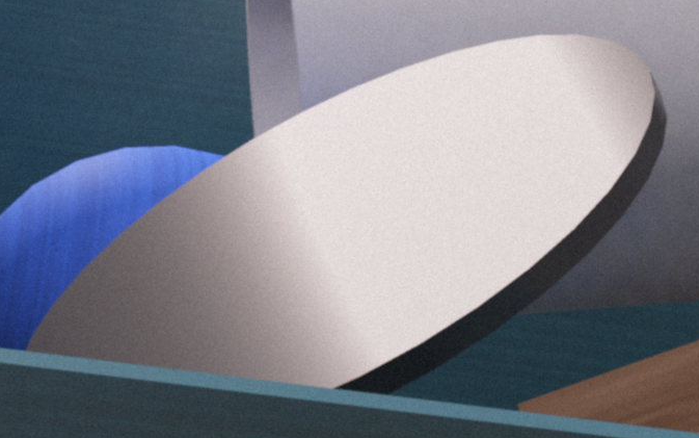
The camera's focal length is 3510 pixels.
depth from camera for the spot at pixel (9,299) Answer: ~20.5 inches
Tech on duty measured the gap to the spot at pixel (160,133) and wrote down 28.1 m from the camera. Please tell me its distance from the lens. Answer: 28.1 m can't be right. It looks like about 28.1 inches.
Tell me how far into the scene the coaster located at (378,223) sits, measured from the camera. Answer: ~18.5 inches
